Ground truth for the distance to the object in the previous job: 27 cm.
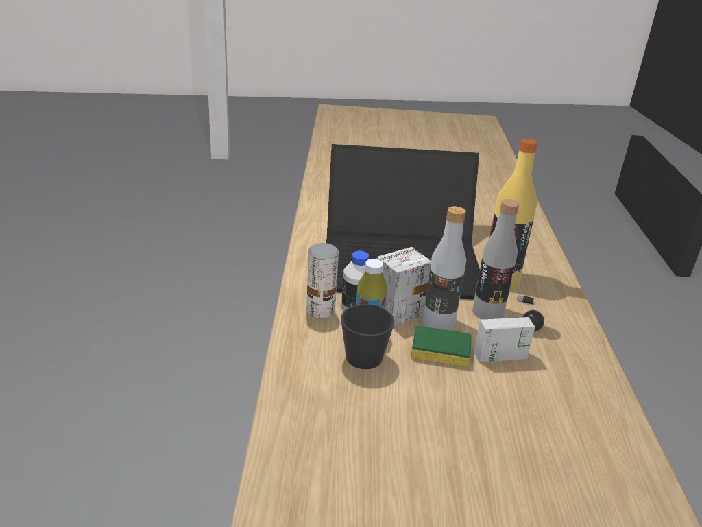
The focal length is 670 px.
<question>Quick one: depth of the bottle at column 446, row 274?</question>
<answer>115.6 cm</answer>
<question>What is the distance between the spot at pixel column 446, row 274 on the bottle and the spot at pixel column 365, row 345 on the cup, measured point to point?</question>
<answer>19.6 cm</answer>
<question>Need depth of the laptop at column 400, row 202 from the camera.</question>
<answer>147.7 cm</answer>
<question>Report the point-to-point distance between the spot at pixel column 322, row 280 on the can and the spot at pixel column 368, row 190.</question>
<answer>35.5 cm</answer>
